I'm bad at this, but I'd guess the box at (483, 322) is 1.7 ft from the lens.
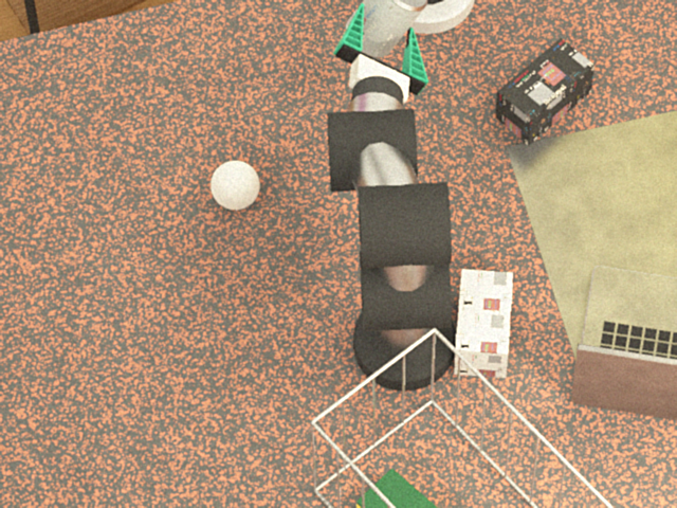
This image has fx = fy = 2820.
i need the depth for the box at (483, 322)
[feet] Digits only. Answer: 12.5
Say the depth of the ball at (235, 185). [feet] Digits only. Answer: 12.9
